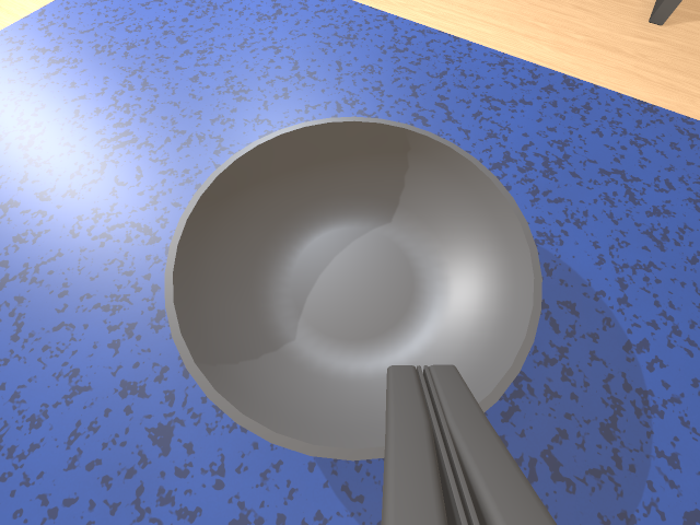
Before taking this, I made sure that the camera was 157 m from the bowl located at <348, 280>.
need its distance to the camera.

About 157 millimeters, going by the photo. Is 157 m a typo?

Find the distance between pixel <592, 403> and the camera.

138 millimeters.

